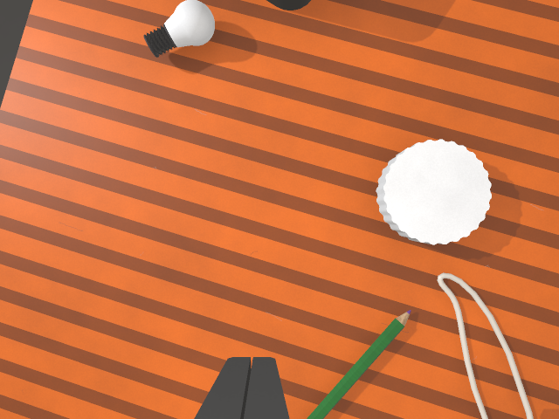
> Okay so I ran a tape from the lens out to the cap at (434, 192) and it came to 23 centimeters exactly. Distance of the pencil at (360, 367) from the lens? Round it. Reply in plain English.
The camera is 24 centimeters from the pencil at (360, 367).
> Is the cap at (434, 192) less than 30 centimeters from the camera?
yes
